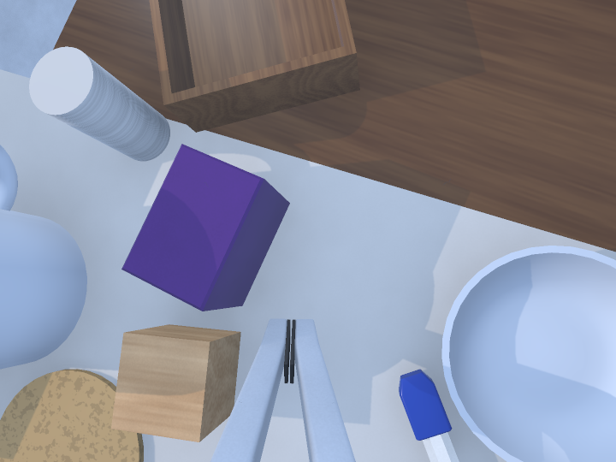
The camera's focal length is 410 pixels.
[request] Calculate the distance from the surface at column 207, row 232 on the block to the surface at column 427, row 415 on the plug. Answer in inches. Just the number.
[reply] 5
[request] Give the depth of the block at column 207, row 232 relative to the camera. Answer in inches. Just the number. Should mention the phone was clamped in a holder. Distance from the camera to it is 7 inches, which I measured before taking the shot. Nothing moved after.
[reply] 7
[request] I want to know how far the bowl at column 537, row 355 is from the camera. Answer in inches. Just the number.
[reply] 8
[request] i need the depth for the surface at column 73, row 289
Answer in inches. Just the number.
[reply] 9
